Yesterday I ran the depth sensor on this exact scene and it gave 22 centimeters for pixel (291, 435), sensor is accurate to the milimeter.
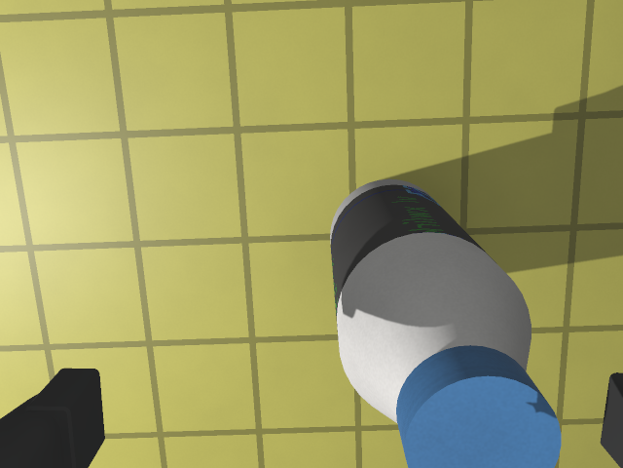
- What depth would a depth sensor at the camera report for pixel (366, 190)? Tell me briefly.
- 18.5 centimeters.
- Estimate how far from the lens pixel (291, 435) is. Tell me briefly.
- The answer is 22 centimeters.
